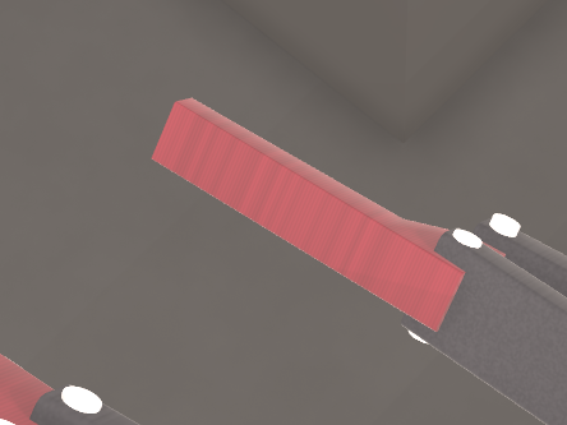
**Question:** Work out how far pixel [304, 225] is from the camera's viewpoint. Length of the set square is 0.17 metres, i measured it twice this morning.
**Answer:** 0.363 metres

